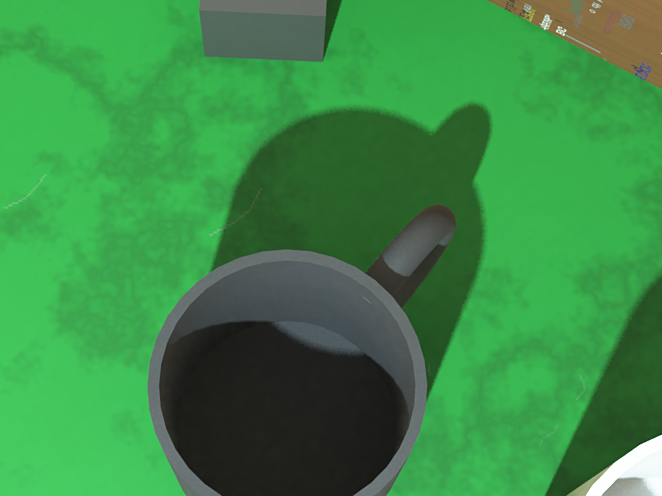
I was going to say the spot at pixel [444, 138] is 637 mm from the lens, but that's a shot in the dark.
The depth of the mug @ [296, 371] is 509 mm.
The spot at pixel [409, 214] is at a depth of 527 mm.
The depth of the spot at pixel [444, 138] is 533 mm.
